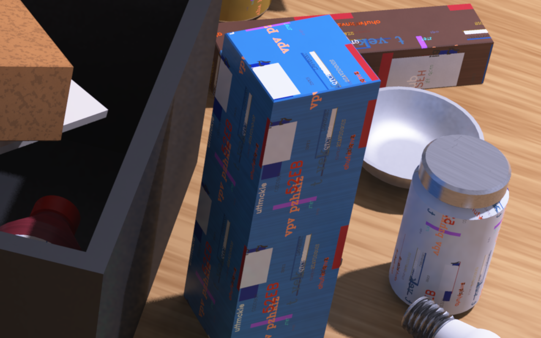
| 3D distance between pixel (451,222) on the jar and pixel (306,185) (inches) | 5 |
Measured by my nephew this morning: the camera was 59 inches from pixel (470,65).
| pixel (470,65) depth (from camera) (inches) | 59 |
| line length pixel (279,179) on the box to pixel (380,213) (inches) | 9 |
